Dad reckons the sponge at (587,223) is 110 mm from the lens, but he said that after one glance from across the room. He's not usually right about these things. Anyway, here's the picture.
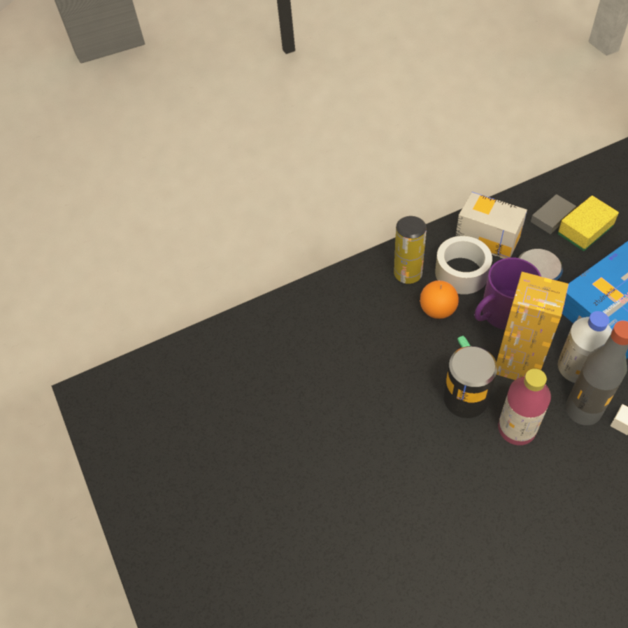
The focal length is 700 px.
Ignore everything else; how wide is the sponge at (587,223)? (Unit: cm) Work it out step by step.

Distance ~ 135.1 cm
Opposite edges: (575, 208), (600, 237)
Span in the image = sqrt((600 - 575)**2 + (237 - 208)**2) = 38 px
Physical span = distance * span in the image / focal length = 135.1 * 38 / 700 = 7.3 cm
